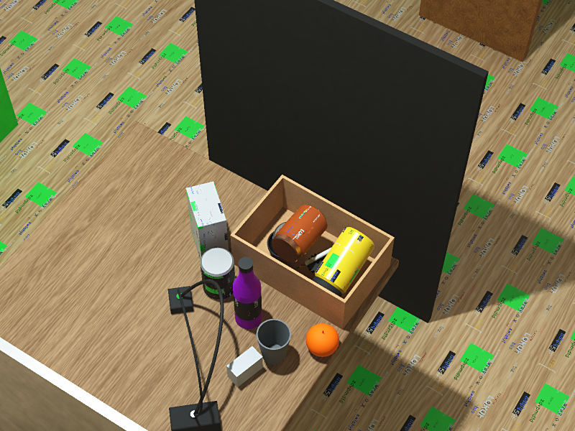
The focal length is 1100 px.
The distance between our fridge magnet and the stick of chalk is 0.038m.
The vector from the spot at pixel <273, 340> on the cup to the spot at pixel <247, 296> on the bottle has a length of 0.14m.
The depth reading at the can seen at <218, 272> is 2.38m.
